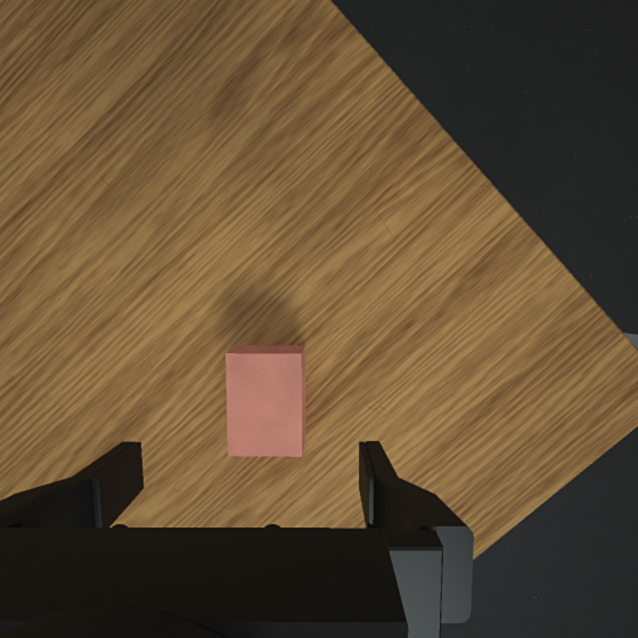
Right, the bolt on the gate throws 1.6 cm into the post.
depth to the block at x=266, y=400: 17.1 cm
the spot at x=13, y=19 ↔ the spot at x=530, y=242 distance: 31.6 cm
